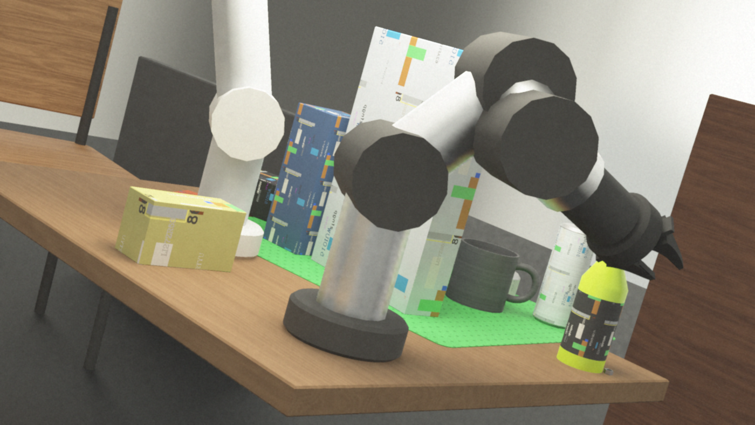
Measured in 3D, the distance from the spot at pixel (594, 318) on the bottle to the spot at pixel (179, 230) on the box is 0.48 meters.
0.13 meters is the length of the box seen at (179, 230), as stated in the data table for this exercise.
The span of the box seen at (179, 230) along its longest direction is 0.13 meters.
